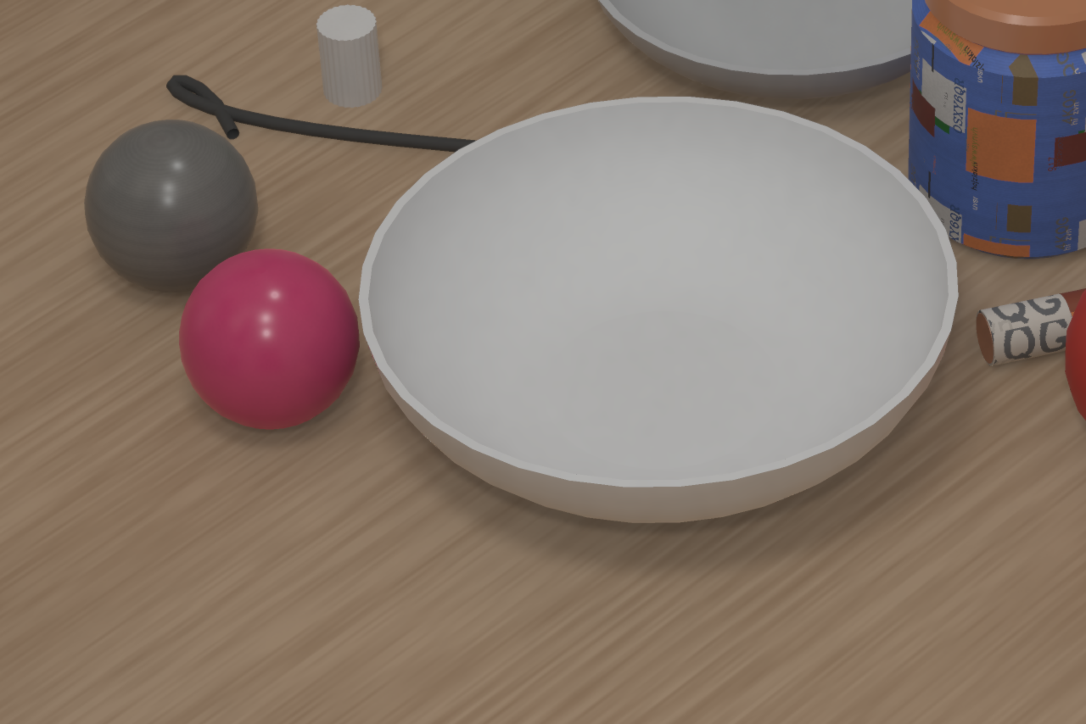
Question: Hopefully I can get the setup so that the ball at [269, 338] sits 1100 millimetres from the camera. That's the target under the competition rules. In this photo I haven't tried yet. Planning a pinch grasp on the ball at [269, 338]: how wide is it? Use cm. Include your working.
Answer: Depth: about 121.6 cm
Edges: (203, 398), (336, 279)
Span in the image = sqrt((336 - 203)^2 + (398 - 279)^2) = 178 px
Focal length: about 3900 px
Real span = depth * span in the image / focal length = 121.6 * 178 / 3900 = 5.5 cm
